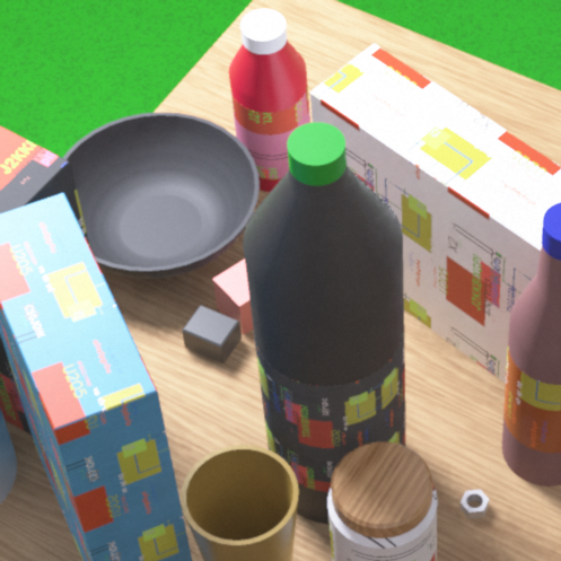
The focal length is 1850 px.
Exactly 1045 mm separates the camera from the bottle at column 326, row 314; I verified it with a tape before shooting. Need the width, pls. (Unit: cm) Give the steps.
Depth = 104.5 cm (from the question)
Endpoints: (254, 331), (403, 313)
Apparent span = sqrt((403 - 254)^2 + (331 - 313)^2) = 150 px
Real span = depth * apparent span / focal length = 104.5 * 150 / 1850 = 8.5 cm
